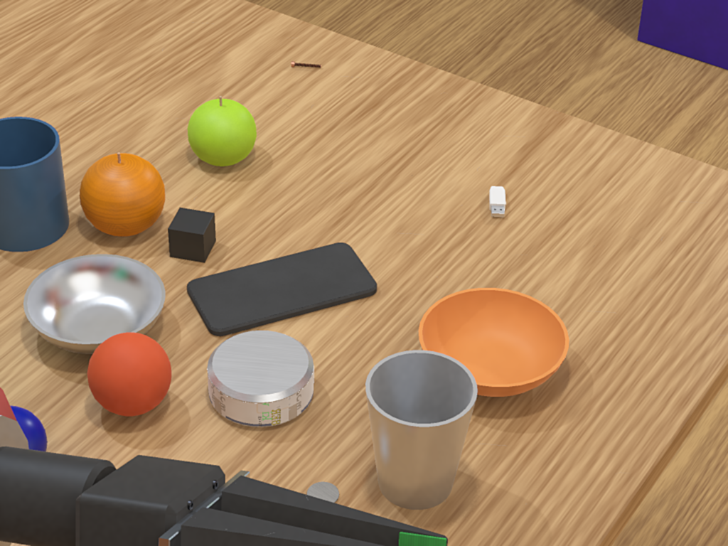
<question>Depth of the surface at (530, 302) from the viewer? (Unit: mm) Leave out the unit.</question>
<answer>1309</answer>
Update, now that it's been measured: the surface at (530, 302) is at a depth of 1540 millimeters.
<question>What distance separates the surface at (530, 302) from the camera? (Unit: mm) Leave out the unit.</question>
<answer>1540</answer>
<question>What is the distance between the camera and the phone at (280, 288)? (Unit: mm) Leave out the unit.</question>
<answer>1594</answer>
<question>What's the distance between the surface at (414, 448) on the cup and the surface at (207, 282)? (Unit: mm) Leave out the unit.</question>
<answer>379</answer>
